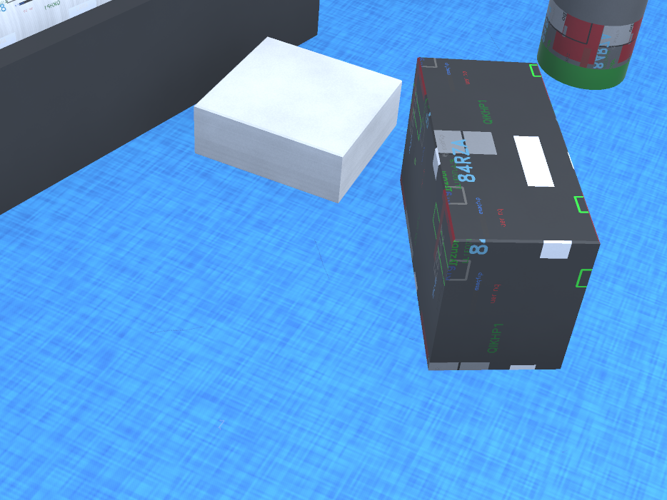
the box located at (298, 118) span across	9 centimetres
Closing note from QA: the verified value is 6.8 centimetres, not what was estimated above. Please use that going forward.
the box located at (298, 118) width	6.8 centimetres
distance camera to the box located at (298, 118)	39.1 centimetres
